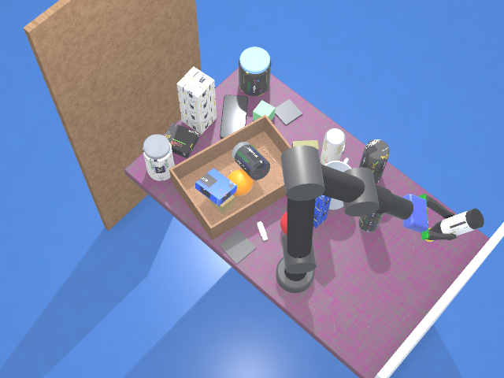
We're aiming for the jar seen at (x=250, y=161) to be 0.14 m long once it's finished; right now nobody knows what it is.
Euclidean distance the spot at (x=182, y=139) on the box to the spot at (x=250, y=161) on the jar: 0.23 m.
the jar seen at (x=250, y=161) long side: 0.11 m.
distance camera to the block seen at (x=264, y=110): 2.07 m.
